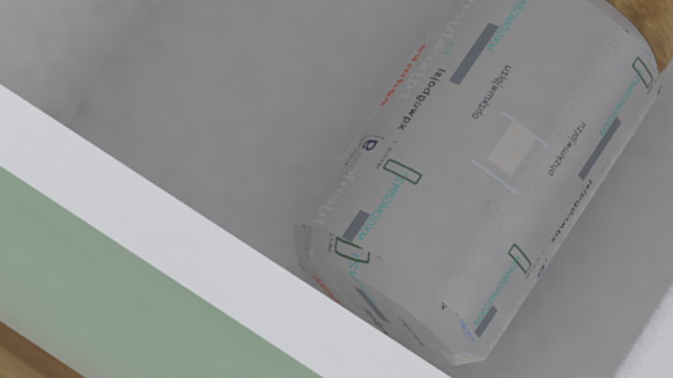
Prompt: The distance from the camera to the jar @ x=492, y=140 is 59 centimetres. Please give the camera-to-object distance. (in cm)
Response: 59

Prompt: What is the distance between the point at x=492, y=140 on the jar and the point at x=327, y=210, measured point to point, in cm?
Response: 4.6

